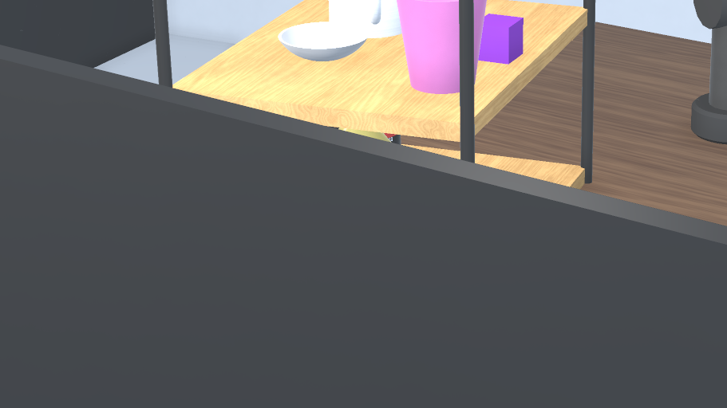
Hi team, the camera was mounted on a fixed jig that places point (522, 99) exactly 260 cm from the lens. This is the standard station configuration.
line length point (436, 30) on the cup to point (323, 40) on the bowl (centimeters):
23
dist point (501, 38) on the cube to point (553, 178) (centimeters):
30
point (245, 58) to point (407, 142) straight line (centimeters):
43
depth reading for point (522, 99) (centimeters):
260
